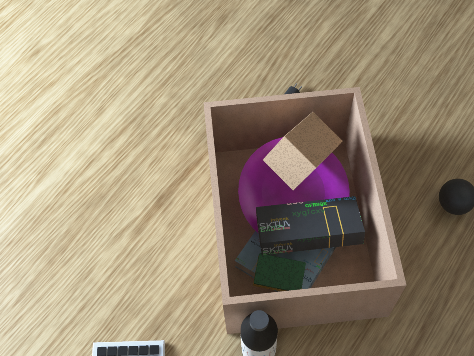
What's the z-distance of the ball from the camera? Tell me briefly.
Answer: I'd say 1.274 m.
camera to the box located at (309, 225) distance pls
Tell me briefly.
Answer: It's roughly 1.199 m from the lens.
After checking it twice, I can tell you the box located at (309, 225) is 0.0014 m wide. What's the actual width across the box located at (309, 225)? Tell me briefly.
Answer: That 0.0014 m doesn't fit this picture. I'd estimate 0.091 m.
